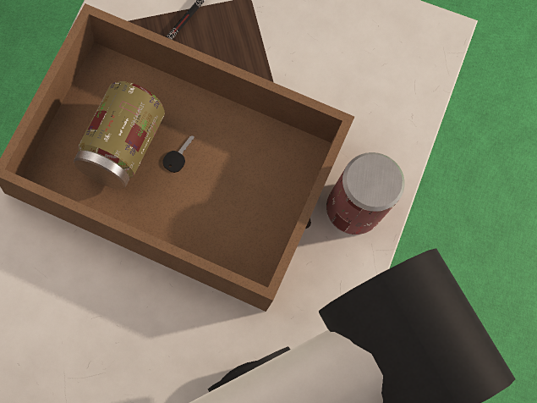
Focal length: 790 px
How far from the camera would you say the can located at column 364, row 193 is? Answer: Relative to the camera, the can located at column 364, row 193 sits at a depth of 36.6 in.
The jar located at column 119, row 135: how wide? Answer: Edge to edge, the jar located at column 119, row 135 spans 3.1 in.
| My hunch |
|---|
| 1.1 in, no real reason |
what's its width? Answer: In reality, the jar located at column 119, row 135 is 3.1 in wide.
